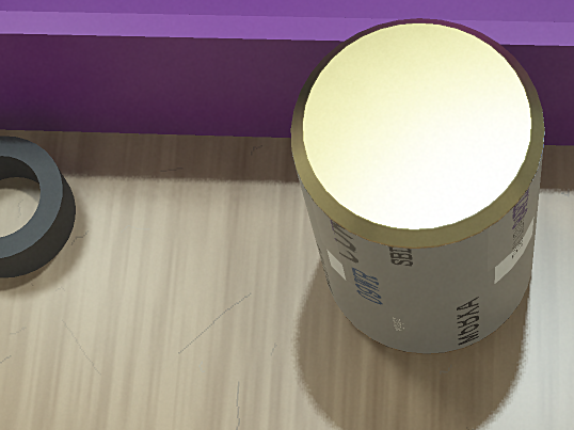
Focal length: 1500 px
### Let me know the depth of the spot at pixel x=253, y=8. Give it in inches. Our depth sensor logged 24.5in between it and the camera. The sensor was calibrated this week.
24.5in

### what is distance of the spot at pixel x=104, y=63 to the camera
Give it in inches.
21.9in

